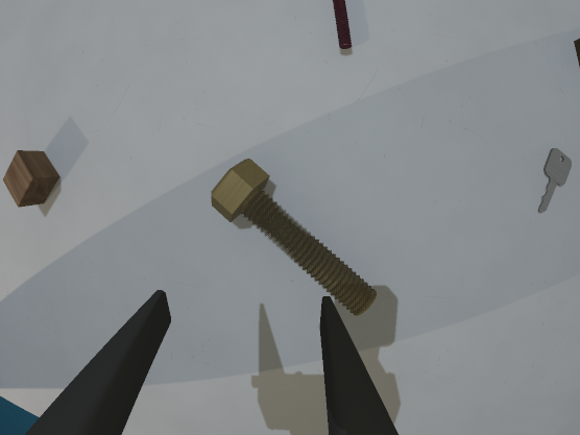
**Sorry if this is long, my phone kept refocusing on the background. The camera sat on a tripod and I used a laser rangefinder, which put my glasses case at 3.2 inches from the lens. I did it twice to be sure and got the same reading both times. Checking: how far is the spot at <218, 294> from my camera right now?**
8.6 inches.

